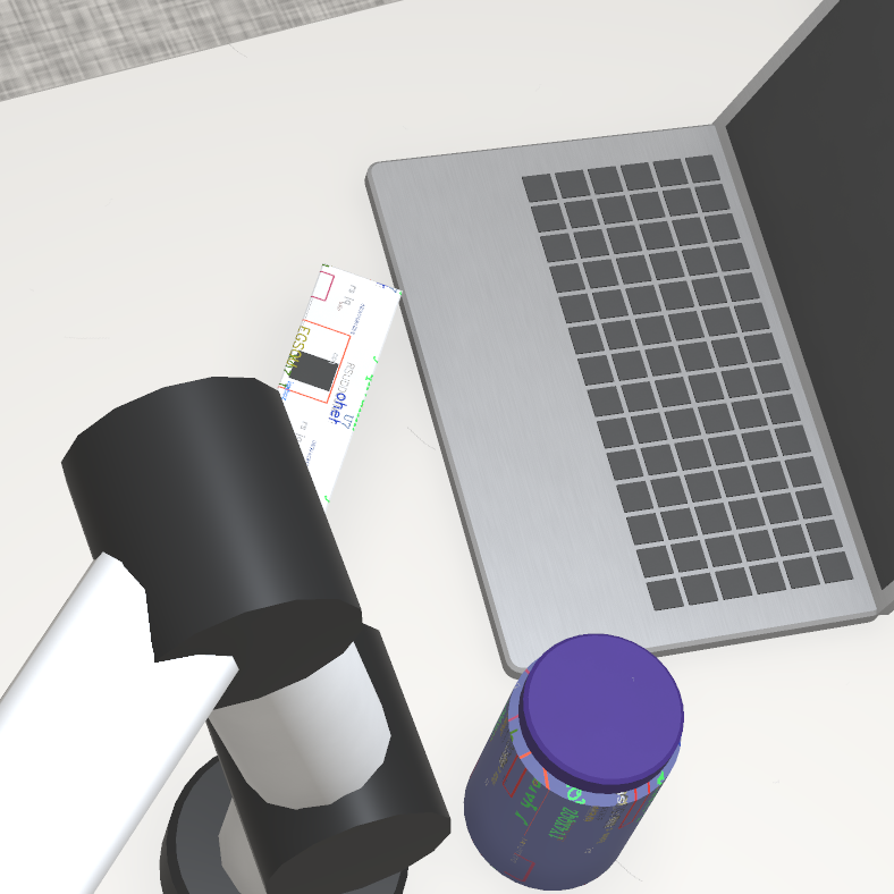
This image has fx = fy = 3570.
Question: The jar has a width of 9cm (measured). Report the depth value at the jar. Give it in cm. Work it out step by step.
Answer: True span = 9.0 cm (given)
Endpoints: (498, 718), (649, 805)
Span in pixels = √((649 − 498)² + (805 − 718)²) = 174 px
Depth = focal length × true span ÷ span in pixels = 3570 × 9.0 ÷ 174 = 184.7 cm
